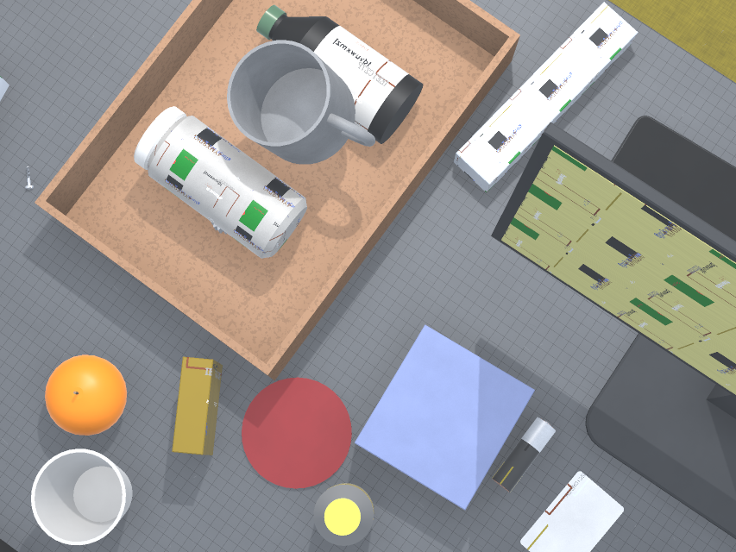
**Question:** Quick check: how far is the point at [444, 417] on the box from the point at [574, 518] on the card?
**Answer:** Going straight from the point at [444, 417] on the box to the point at [574, 518] on the card covers 16.1 cm.

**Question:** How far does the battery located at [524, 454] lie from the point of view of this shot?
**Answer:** Measured from the camera, the battery located at [524, 454] is 114.3 cm away.

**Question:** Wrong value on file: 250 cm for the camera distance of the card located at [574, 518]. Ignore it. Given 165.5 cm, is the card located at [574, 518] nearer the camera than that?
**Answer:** yes

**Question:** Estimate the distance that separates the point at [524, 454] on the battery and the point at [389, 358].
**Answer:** The direct distance between the point at [524, 454] on the battery and the point at [389, 358] works out to 15.1 cm.

